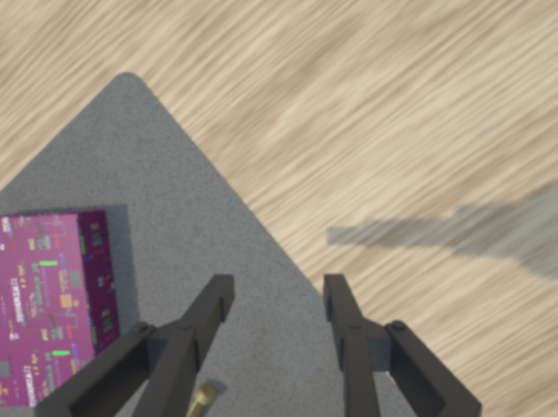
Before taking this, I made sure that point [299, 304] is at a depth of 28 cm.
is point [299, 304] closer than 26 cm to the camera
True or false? false
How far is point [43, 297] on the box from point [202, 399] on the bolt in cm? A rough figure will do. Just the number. 15
